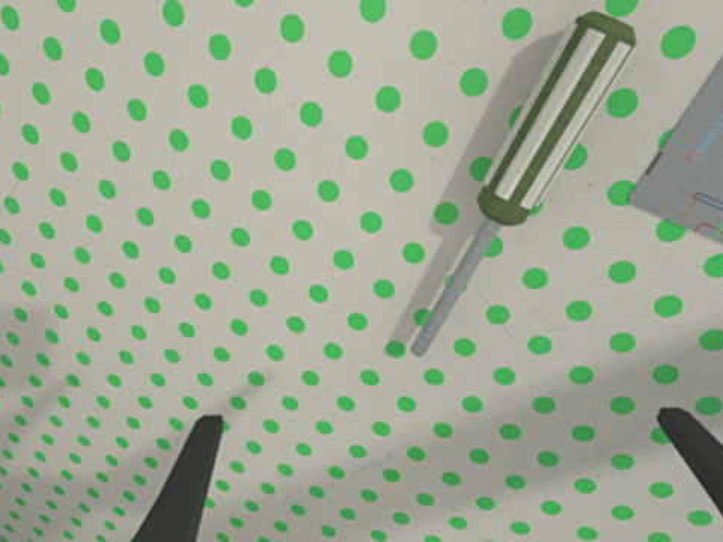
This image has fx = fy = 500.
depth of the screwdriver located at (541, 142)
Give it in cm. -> Depth: 16.8 cm.
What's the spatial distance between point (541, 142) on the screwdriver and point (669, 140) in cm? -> Close to 4.8 cm.
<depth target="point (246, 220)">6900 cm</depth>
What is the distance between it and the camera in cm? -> About 23 cm, going by the photo. Is 6900 cm a typo?
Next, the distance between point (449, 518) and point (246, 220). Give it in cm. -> Roughly 19.5 cm.
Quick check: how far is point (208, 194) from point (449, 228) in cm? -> approx 11.1 cm
